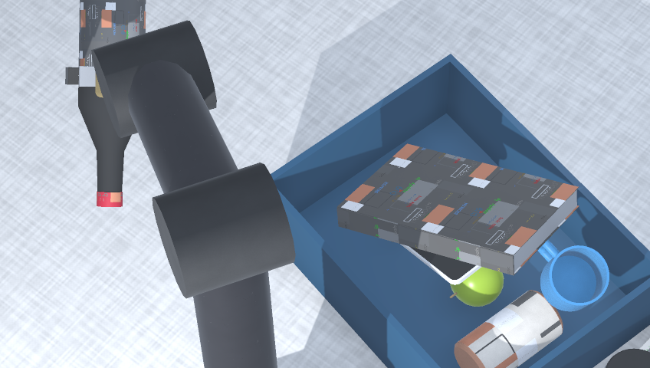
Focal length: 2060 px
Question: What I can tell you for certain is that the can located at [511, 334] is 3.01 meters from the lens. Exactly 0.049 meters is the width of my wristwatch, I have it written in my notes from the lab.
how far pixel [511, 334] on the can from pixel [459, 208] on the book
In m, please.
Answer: 0.2

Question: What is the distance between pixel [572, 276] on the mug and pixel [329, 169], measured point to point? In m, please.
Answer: 0.42

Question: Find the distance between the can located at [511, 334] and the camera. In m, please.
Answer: 3.01

